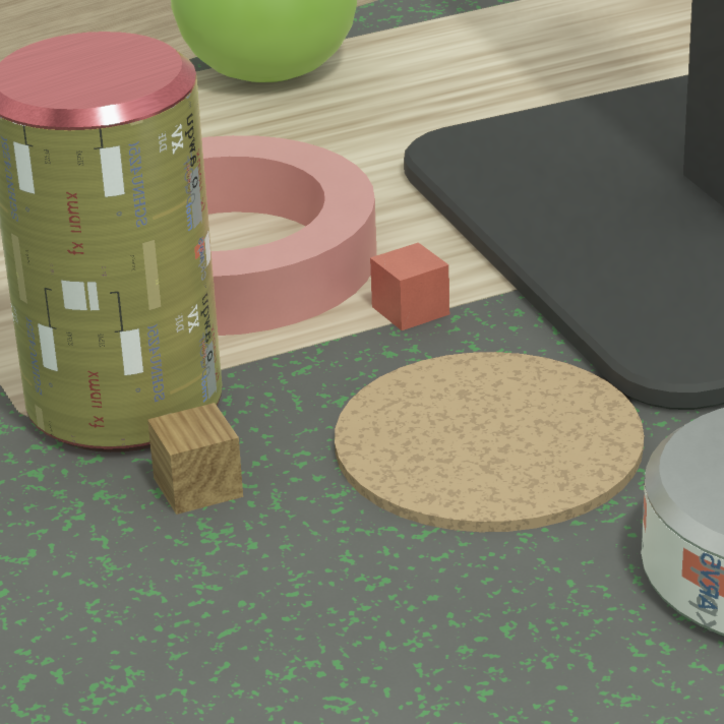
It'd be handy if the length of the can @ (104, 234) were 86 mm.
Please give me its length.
133 mm.
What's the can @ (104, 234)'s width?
64 mm.
